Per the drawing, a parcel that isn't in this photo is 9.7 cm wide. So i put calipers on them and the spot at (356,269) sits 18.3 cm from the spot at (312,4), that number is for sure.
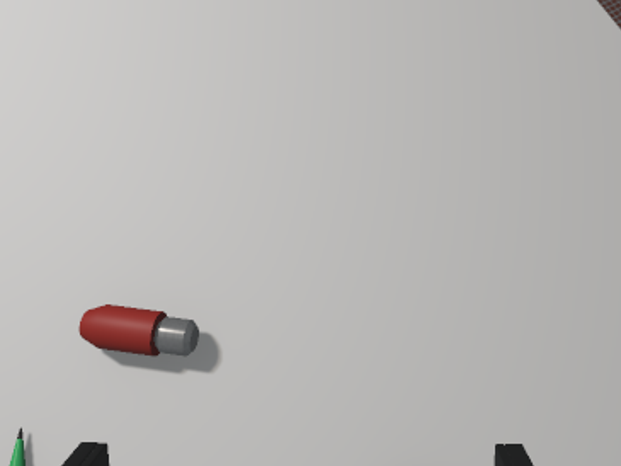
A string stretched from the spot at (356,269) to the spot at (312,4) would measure 18.3 cm.
